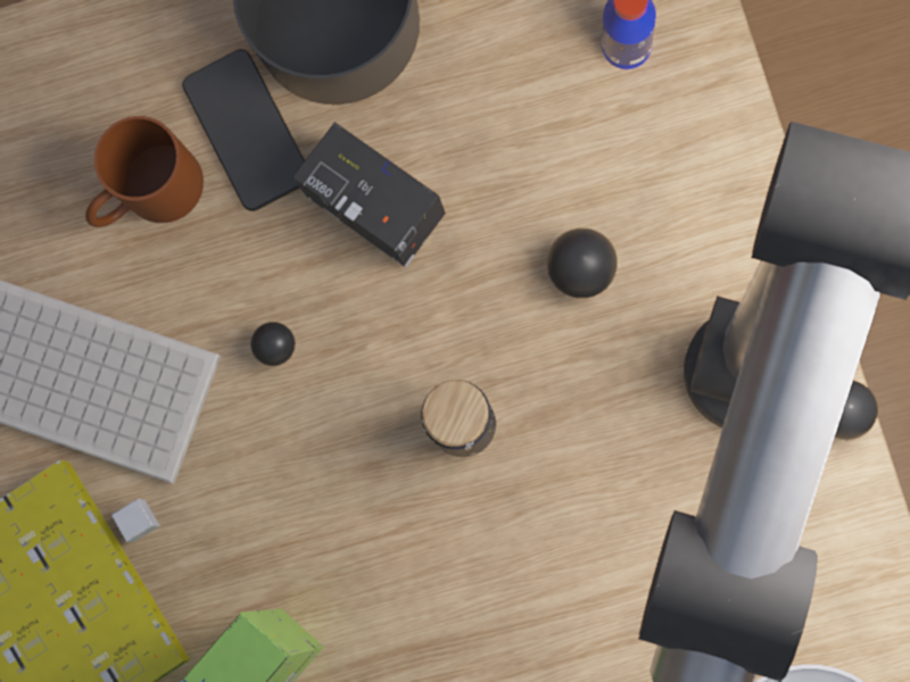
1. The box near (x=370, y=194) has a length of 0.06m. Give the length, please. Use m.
0.06
